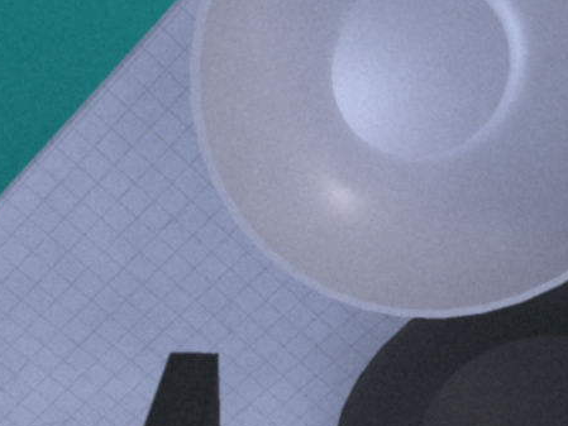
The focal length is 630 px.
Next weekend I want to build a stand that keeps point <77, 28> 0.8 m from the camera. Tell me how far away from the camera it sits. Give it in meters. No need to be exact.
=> ~0.94 m
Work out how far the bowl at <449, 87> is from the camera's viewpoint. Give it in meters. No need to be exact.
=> ~0.23 m
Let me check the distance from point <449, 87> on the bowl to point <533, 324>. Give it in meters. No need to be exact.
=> ~0.1 m
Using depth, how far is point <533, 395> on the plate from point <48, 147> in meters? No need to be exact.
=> ~0.23 m
